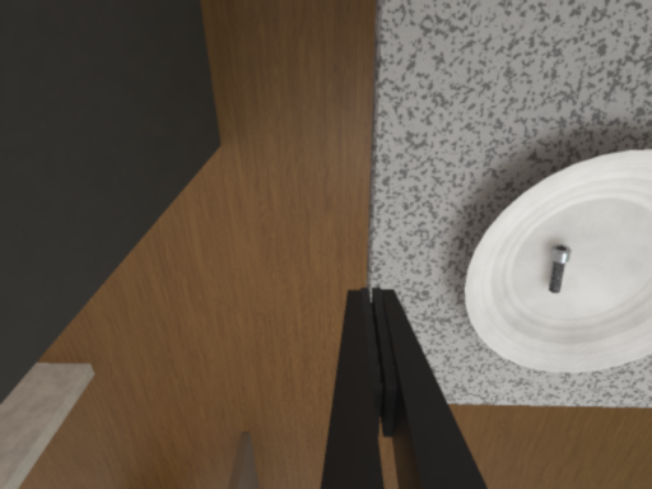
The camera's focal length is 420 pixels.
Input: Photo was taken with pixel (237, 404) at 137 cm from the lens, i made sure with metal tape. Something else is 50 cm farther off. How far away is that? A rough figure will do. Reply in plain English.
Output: Going by the figure you gave, it's 187 cm.
